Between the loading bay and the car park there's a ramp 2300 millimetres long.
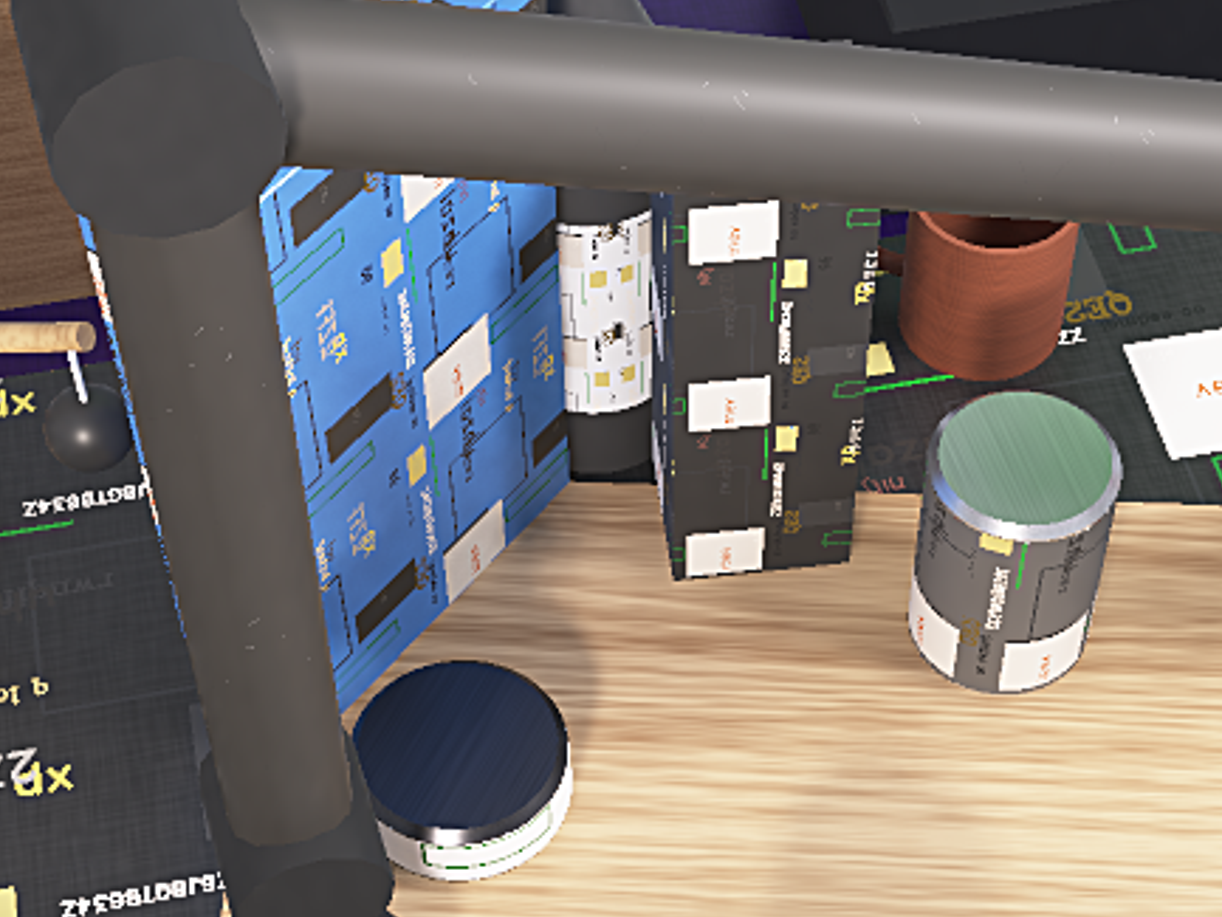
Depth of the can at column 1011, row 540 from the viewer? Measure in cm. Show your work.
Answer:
Physical span ≈ 7.1 cm
Edge pixels: (919, 530), (1104, 556)
Apparent span = √((1104 − 919)² + (556 − 530)²) = 187 px
Focal length ≈ 2650 px
Distance = focal length × physical span ÷ apparent span = 2650 × 7.1 ÷ 187 = 100.6 cm
